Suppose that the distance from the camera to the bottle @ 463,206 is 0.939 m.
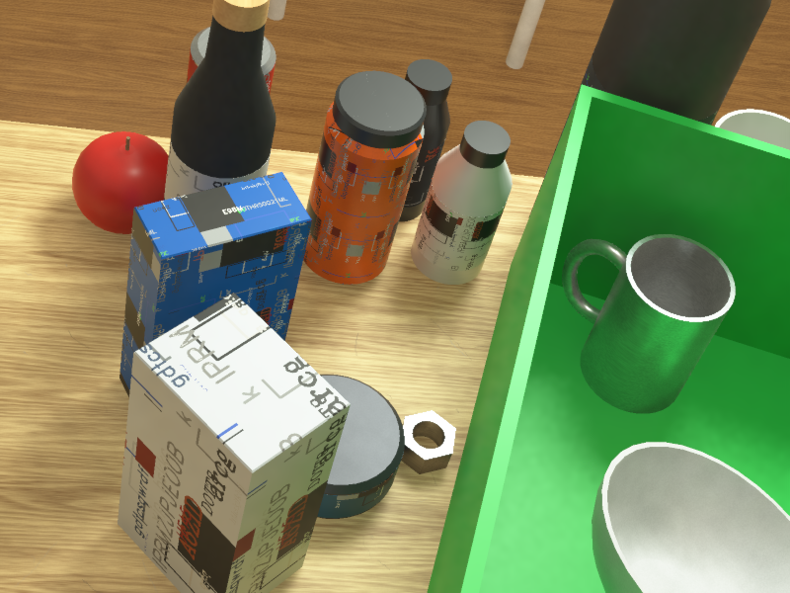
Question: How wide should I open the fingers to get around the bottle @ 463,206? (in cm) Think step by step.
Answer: Depth = 93.9 cm (from the question)
Edges: (429, 190), (501, 214)
Size in the image = √((501 - 429)² + (214 - 190)²) = 76 px
Focal length ≈ 1450 px
Physical size = depth × size in the image / focal length = 93.9 × 76 / 1450 = 4.9 cm
